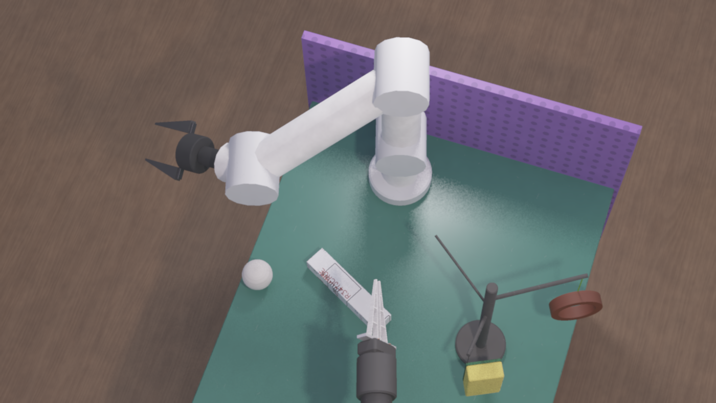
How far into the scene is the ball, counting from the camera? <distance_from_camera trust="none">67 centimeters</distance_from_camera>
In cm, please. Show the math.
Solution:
Physical size ≈ 6.5 cm
Edges: (242, 274), (272, 274)
Size in pixels = 272 - 242 = 30 px
Focal length ≈ 1350 px
Distance = focal length * physical size / size in pixels = 1350 * 6.5 / 30 = 292.5 cm
